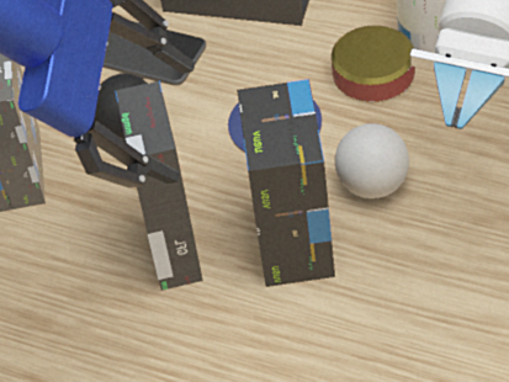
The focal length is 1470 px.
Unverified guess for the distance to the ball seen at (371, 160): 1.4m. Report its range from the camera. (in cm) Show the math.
Real span ≈ 6.9 cm
Edge pixels: (345, 134), (397, 187)
Apparent span = sqrt((397 - 345)^2 + (187 - 134)^2) = 74 px
Depth = focal length * real span / apparent span = 1470 * 6.9 / 74 = 137.1 cm
